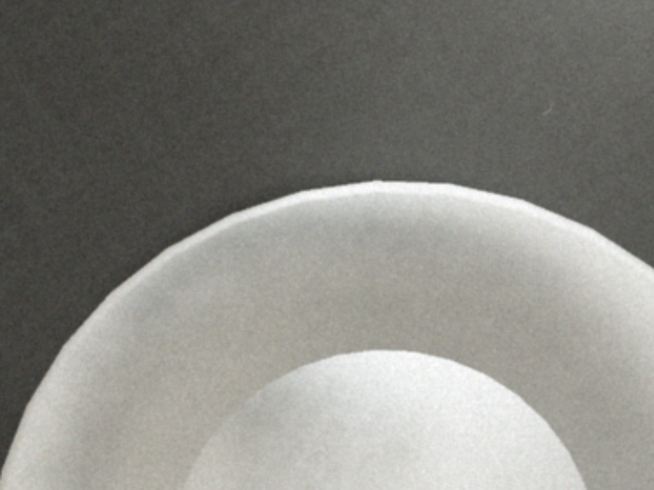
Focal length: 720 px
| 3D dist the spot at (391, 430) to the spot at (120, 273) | 9.5 cm. |
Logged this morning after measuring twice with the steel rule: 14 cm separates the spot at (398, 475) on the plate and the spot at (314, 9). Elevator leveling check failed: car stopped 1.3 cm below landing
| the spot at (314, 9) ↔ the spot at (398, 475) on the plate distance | 14 cm. |
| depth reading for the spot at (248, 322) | 20.6 cm. |
